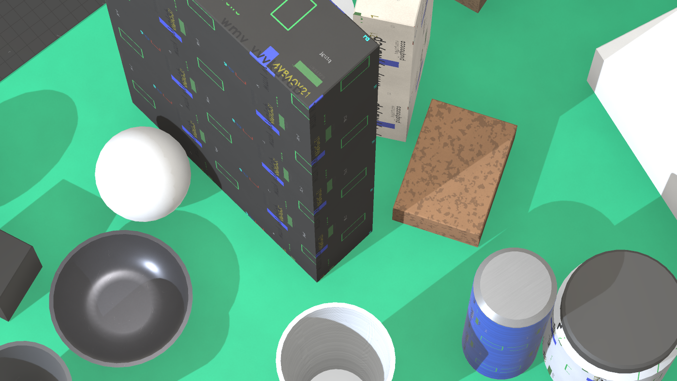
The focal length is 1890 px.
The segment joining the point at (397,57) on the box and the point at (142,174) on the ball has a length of 19.6 centimeters.
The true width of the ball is 6.5 centimeters.
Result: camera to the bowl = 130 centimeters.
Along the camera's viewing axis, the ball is 126.9 centimeters out.
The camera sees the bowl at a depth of 130 centimeters.
